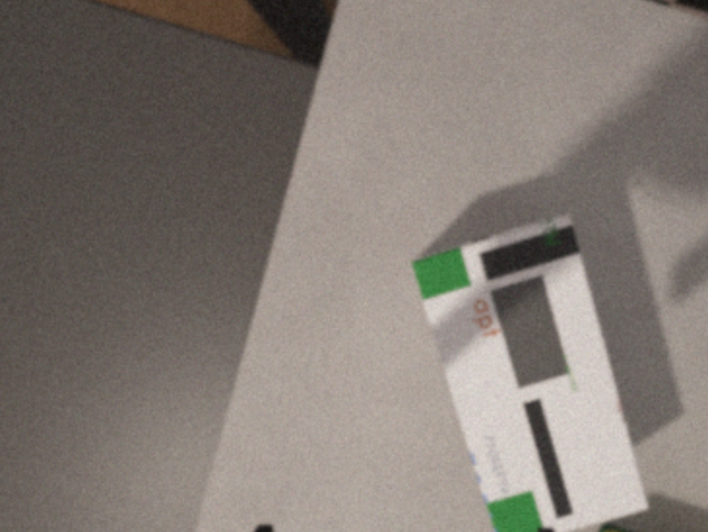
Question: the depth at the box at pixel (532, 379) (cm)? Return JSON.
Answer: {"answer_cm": 21.4}

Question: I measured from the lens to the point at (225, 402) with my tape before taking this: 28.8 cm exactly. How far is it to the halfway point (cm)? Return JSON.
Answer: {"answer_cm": 14.4}

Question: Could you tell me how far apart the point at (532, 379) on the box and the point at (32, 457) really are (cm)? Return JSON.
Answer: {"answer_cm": 23.8}

